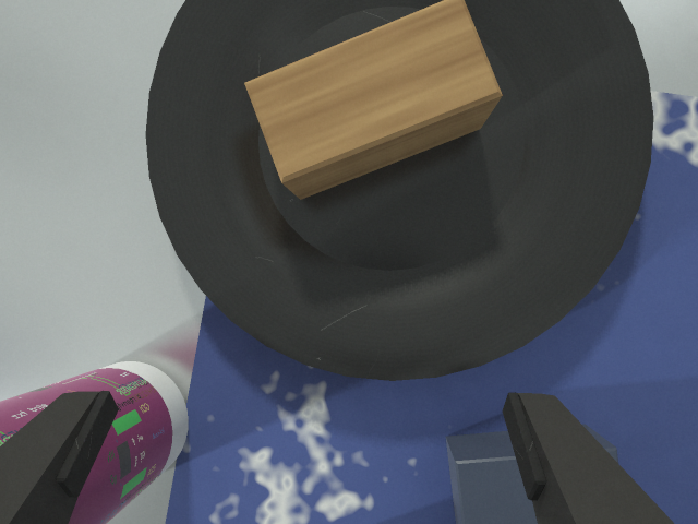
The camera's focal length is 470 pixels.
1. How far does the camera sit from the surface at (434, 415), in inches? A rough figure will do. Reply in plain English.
About 8 in.
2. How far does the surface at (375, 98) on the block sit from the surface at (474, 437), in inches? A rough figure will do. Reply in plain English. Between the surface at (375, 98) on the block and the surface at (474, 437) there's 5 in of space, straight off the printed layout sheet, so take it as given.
Straight line: 5 in.
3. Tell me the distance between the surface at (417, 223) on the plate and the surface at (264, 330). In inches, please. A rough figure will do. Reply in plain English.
It comes to 3 in.
